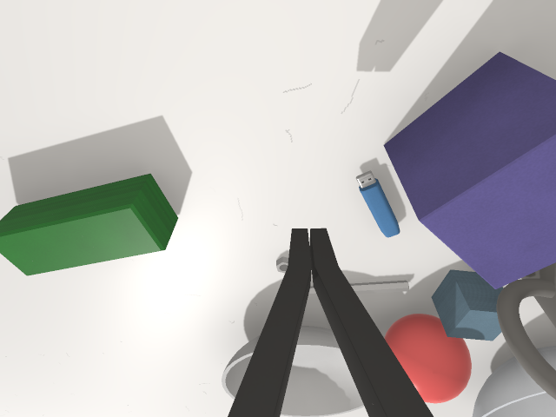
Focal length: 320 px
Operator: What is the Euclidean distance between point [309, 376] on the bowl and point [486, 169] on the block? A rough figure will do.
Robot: 10 in
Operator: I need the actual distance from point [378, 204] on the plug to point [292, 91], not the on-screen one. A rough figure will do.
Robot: 3 in
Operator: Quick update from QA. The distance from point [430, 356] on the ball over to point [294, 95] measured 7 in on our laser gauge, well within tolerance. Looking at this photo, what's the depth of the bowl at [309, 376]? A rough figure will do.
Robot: 12 in
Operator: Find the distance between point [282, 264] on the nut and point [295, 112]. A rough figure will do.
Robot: 4 in
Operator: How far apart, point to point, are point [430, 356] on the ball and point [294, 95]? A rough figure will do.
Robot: 7 in
